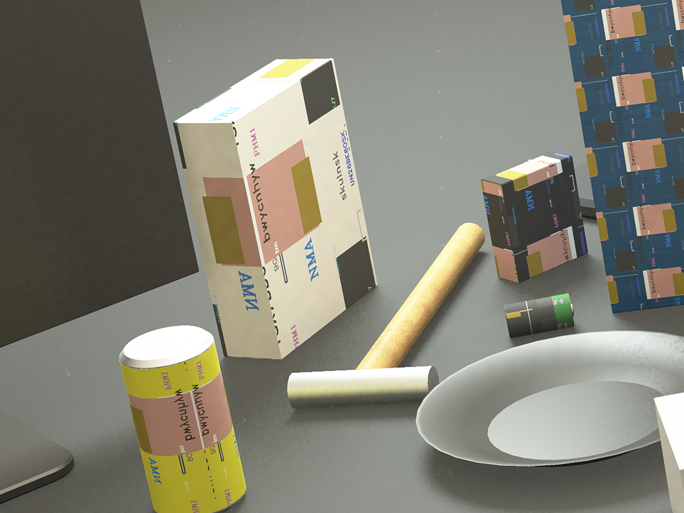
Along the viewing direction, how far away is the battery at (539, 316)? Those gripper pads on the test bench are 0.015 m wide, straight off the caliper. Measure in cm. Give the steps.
Real span ≈ 2.6 cm
Endpoints: (536, 298), (543, 332)
Span in the image = √((543 − 536)² + (332 − 298)²) = 35 px
Focal length ≈ 2650 px
Depth = focal length × real span / span in the image = 2650 × 2.6 / 35 = 196.9 cm
